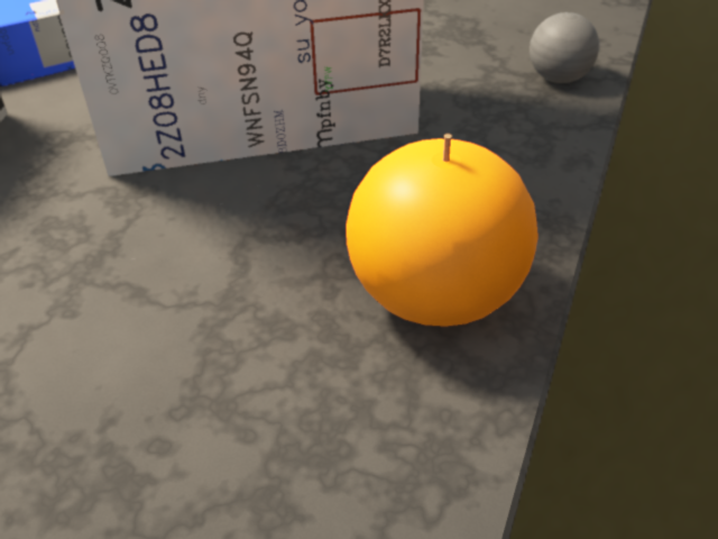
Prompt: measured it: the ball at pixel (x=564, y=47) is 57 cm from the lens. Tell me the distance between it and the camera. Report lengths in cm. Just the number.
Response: 57

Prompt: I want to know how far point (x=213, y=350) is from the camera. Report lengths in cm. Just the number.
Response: 40.1

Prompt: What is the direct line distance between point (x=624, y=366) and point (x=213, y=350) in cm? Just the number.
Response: 141.9

